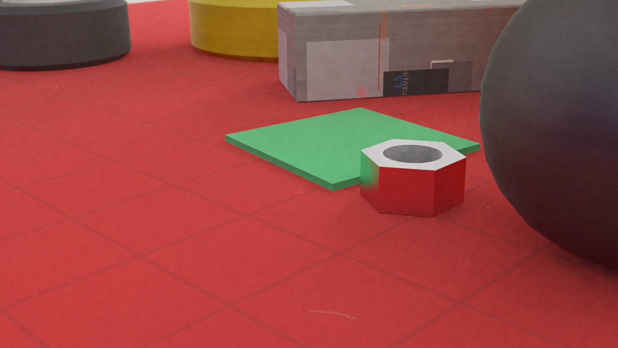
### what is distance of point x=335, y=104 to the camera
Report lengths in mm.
Along the camera's viewing axis, point x=335, y=104 is 308 millimetres out.

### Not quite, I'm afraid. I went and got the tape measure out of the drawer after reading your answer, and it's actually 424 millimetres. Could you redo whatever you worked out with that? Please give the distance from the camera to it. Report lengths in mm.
Relative to the camera, point x=335, y=104 sits at a depth of 424 millimetres.

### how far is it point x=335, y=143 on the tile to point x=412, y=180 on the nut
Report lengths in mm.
A string stretched from point x=335, y=143 on the tile to point x=412, y=180 on the nut would measure 86 millimetres.

